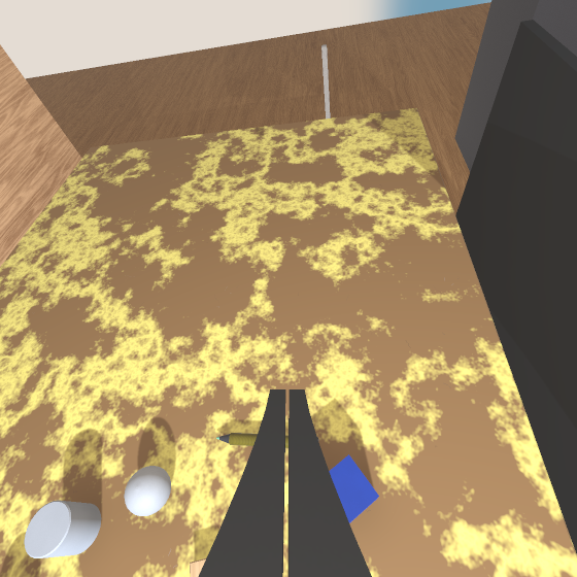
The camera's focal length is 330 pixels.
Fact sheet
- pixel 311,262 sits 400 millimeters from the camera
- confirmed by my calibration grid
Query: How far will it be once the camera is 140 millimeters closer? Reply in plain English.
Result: That would be 260 millimeters.
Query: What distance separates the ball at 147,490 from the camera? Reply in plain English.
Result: Relative to the camera, the ball at 147,490 sits at a depth of 247 millimeters.
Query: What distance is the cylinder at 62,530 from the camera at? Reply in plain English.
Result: The range from the camera to the cylinder at 62,530 is 235 millimeters.
